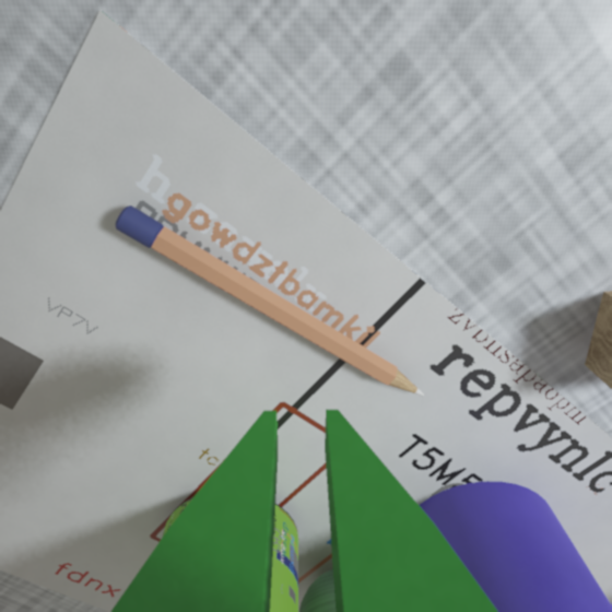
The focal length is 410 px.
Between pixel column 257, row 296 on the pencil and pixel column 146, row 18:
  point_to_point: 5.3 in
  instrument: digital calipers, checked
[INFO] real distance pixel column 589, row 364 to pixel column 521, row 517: 4.4 in
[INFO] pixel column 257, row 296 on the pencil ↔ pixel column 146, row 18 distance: 5.3 in
